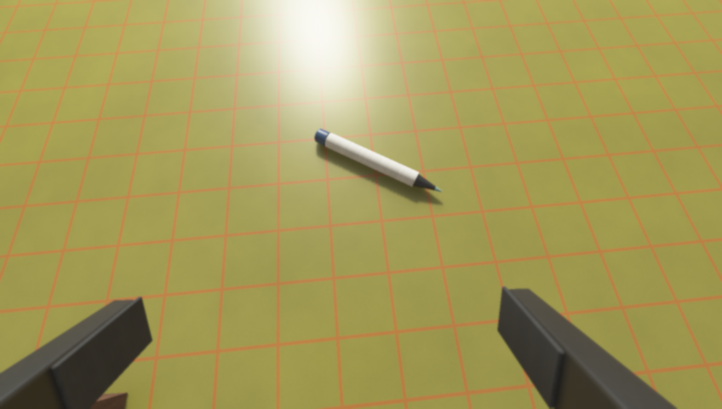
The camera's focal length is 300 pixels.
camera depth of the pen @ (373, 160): 187 mm
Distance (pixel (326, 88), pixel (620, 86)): 214 mm
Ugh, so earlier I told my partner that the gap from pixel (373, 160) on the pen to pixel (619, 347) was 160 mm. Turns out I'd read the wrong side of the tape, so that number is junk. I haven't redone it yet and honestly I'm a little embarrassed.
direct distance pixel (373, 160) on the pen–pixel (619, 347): 164 mm
